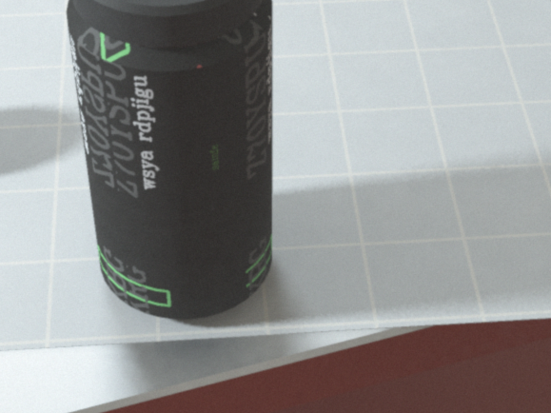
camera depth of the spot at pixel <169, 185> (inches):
16.6
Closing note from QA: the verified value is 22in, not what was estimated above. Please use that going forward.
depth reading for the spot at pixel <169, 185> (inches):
22
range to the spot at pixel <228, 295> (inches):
24.3
